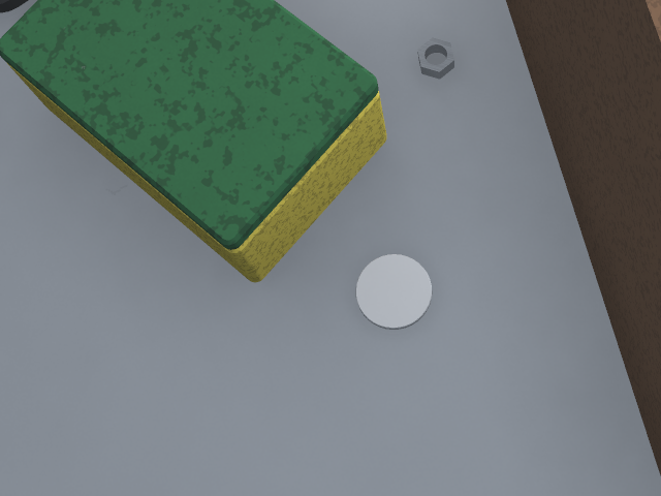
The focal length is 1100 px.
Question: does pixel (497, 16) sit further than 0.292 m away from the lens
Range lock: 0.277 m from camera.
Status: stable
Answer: no

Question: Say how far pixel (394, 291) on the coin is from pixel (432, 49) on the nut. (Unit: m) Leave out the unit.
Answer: 0.063

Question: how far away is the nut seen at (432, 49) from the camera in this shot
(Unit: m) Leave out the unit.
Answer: 0.274

